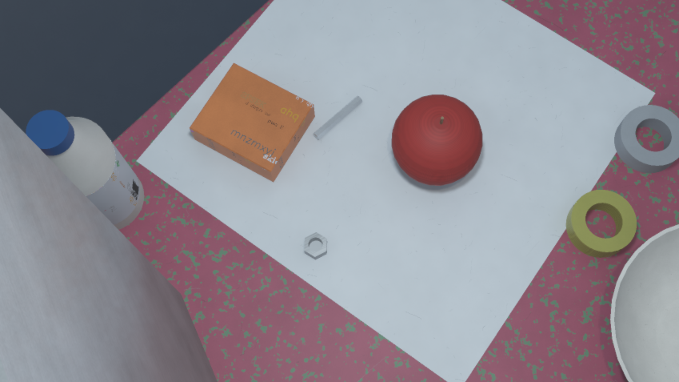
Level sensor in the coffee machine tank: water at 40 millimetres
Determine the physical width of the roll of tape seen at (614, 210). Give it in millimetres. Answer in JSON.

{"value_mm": 60}

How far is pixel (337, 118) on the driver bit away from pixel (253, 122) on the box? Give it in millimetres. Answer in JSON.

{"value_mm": 78}

